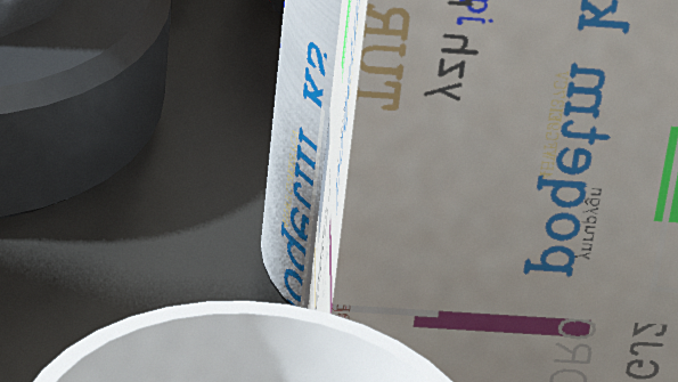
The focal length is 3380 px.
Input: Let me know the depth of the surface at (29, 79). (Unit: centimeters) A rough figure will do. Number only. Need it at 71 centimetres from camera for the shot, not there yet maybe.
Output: 70
